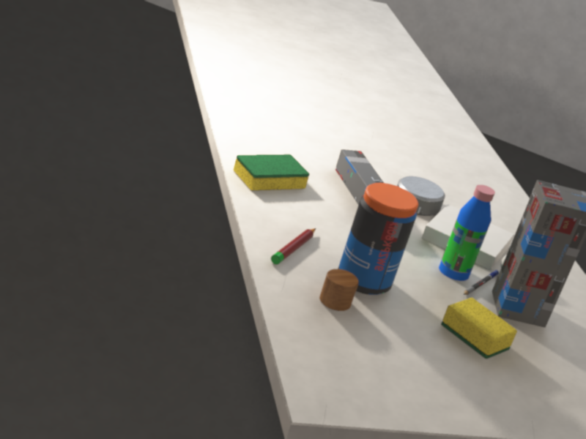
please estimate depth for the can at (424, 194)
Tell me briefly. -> Its depth is about 1.85 m.
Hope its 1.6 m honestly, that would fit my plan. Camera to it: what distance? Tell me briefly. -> 1.85 m.
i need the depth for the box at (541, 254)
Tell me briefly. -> The depth is 1.57 m.
